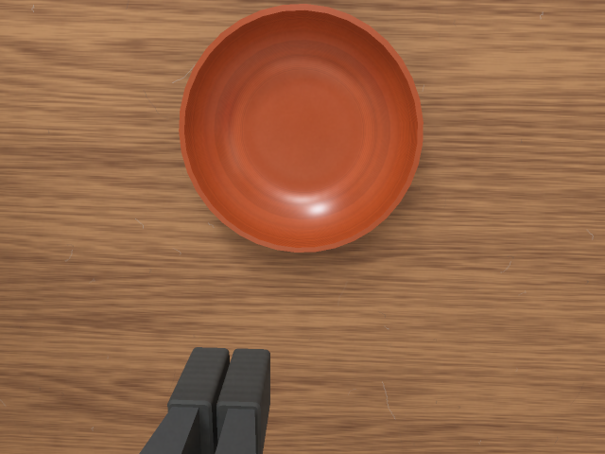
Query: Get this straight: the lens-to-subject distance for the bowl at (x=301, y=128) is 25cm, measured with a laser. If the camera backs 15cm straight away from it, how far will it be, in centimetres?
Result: That comes to 40cm.
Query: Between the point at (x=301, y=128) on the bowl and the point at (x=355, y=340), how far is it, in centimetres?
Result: I get 13.4cm.
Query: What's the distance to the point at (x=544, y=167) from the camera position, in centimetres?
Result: It's 25.3cm away.
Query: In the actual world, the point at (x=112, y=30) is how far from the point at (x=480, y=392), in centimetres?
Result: I get 30cm.
